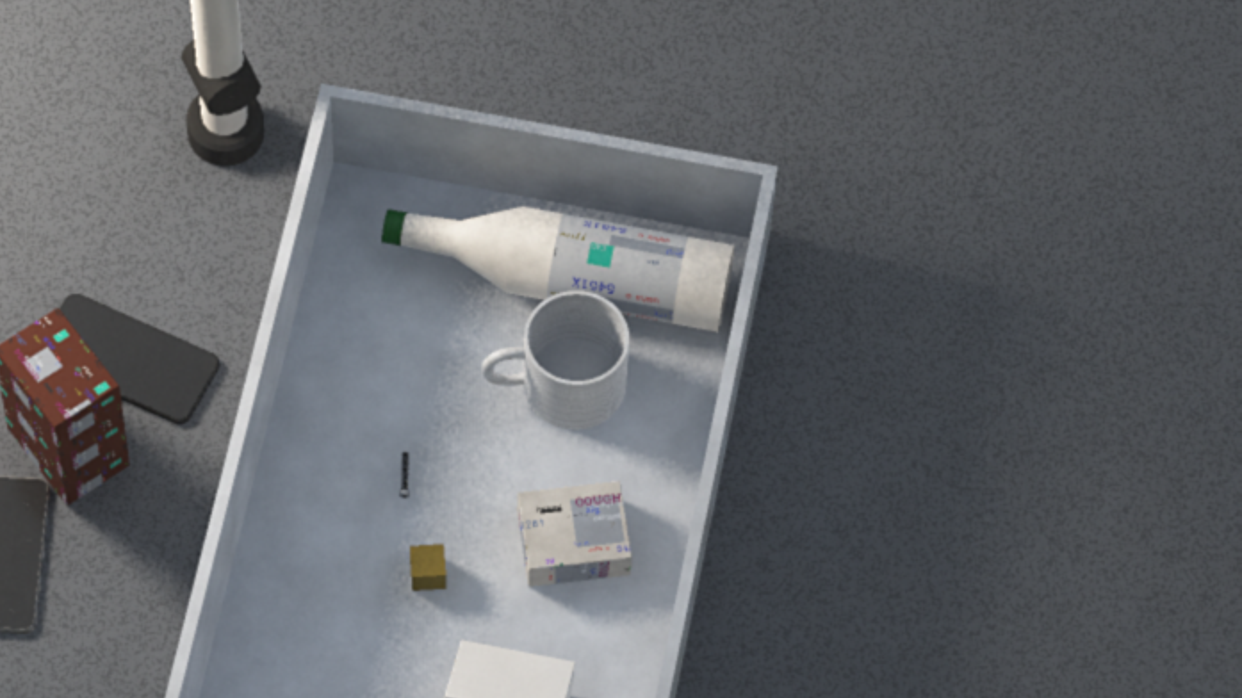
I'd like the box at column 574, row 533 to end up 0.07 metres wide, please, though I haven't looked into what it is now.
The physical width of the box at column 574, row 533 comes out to 0.09 metres.
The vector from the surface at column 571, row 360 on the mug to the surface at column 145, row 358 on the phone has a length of 0.37 metres.
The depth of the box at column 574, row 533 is 4.29 metres.
